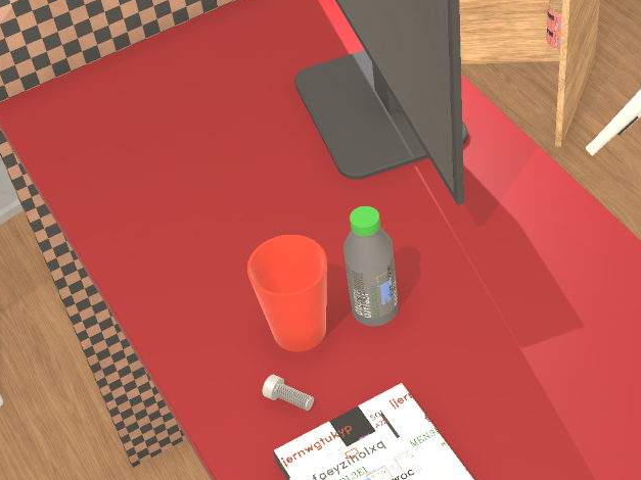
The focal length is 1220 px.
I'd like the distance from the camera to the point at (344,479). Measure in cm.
118.9 centimetres
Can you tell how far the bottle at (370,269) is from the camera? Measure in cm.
126.3 centimetres
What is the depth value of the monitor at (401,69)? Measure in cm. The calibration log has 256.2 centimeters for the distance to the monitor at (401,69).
256.2 centimetres
